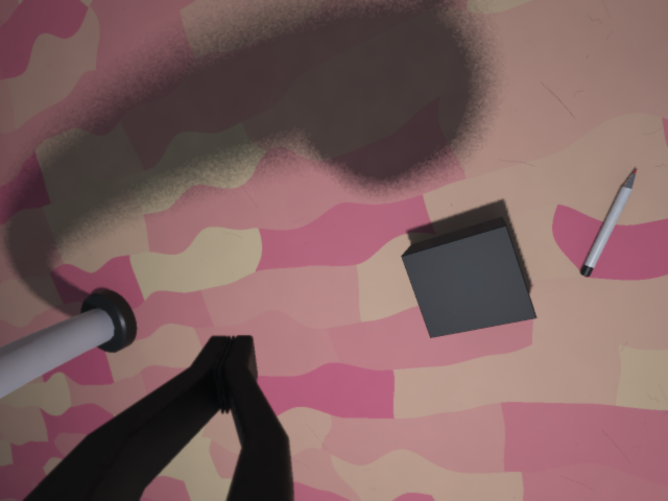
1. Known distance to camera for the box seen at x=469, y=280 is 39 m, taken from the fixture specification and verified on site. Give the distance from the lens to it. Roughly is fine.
About 0.28 m, going by the photo. Is 39 m a typo?
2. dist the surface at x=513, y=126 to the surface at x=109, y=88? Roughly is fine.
0.45 m
